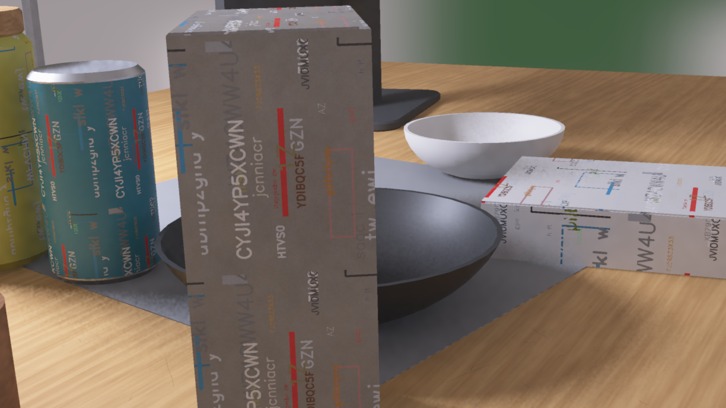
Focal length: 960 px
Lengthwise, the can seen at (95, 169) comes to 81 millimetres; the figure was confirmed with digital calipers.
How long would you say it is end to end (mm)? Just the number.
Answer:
81
